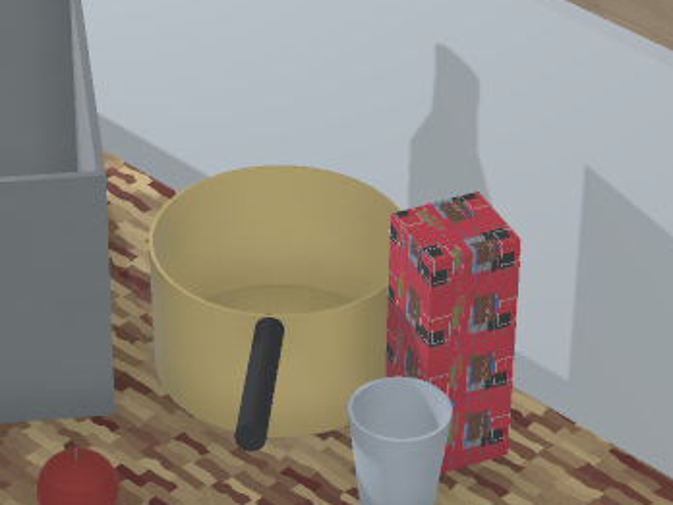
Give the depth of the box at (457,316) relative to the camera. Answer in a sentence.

The depth of the box at (457,316) is 2.13 metres.

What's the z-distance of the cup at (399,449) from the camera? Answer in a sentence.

Relative to the camera, the cup at (399,449) sits at a depth of 2.1 metres.

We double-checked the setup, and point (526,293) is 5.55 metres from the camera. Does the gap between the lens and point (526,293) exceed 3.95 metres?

Yes.

